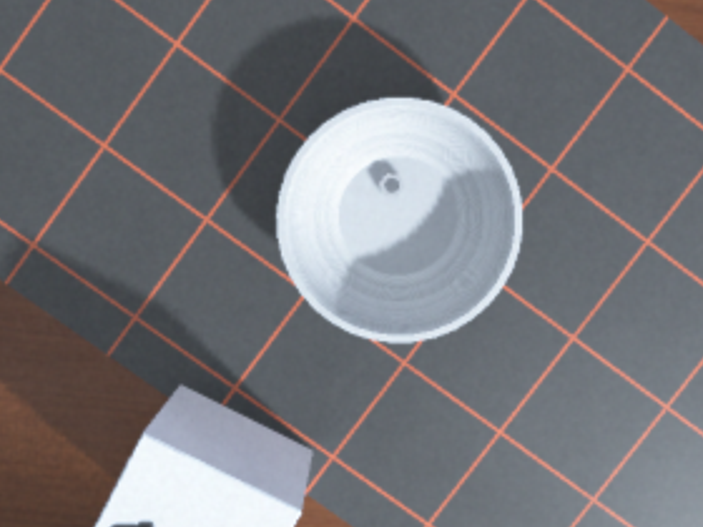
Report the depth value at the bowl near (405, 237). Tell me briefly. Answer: Roughly 36.6 centimeters from the viewpoint.
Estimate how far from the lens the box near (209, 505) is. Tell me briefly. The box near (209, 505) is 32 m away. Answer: 32 m can't be right. It looks like about 32.4 centimeters.
